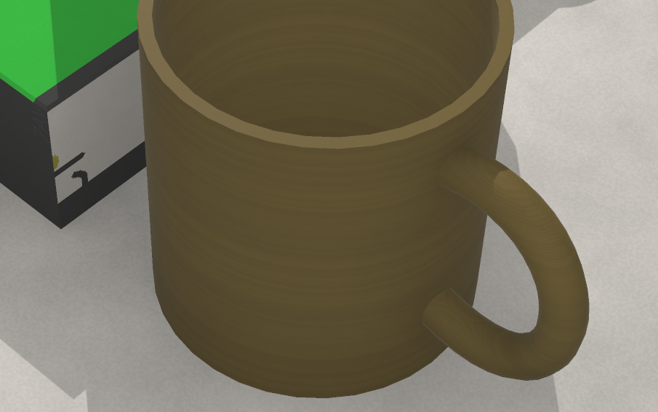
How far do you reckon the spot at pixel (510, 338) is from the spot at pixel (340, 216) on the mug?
approximately 0.049 m
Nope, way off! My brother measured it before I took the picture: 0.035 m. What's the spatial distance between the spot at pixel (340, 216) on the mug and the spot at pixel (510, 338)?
0.035 m
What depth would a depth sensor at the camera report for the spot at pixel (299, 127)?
approximately 0.316 m
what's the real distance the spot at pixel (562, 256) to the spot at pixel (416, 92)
approximately 0.062 m
